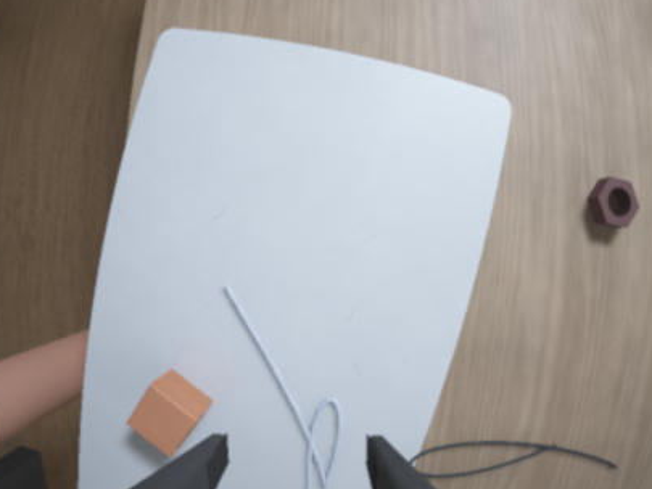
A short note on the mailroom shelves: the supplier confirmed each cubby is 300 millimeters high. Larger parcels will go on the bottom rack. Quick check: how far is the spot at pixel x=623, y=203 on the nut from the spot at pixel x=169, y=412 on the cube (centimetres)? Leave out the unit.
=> 40.5
